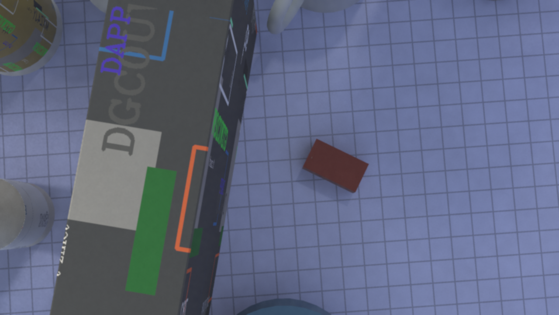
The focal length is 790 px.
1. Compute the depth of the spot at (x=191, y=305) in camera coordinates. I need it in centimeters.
41.3 cm
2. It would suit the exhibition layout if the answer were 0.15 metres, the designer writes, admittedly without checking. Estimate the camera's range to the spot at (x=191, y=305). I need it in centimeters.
41.3 cm
